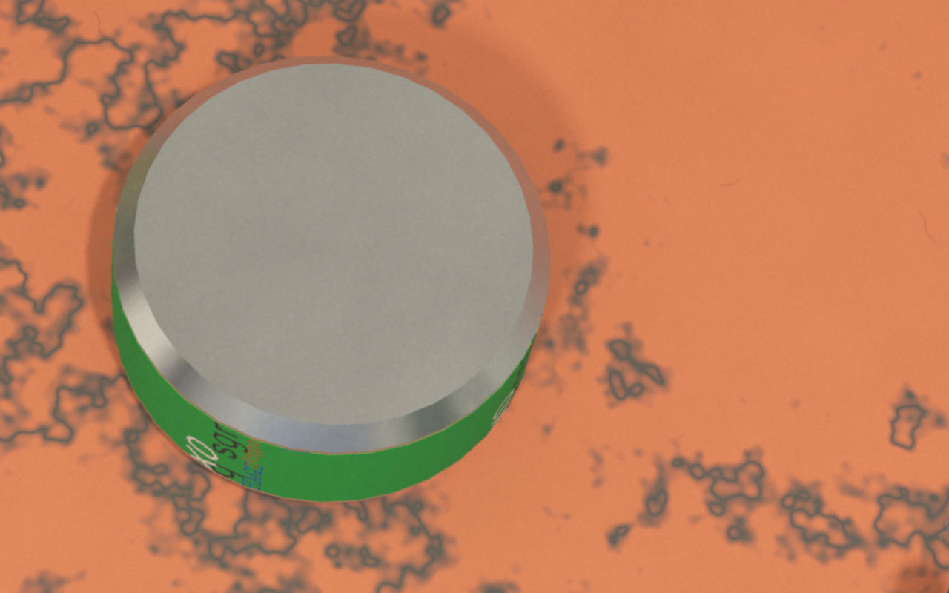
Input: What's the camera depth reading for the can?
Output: Depth: 596 mm.
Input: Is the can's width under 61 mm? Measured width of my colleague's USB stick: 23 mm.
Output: no
